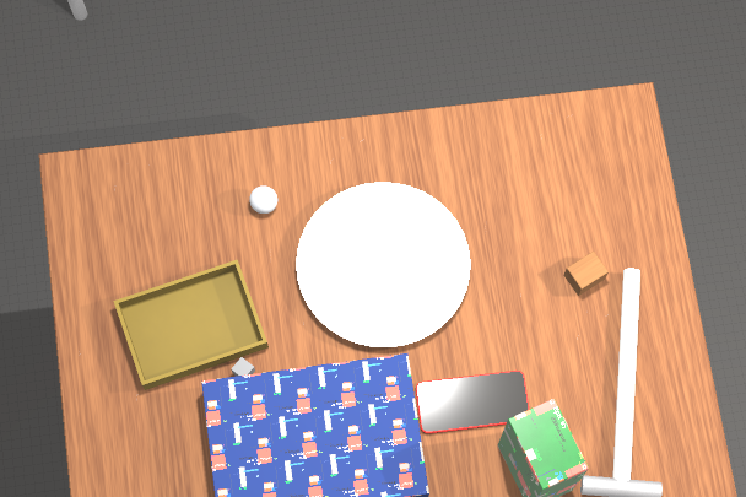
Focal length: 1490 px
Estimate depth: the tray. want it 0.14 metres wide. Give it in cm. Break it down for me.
Real size ≈ 18.1 cm
Edges: (129, 345), (252, 303)
Size in pixels = sqrt((252 - 129)^2 + (345 - 303)^2) = 130 px
Distance from the camera = focal length * real size / size in pixels = 1490 * 18.1 / 130 = 207.5 cm
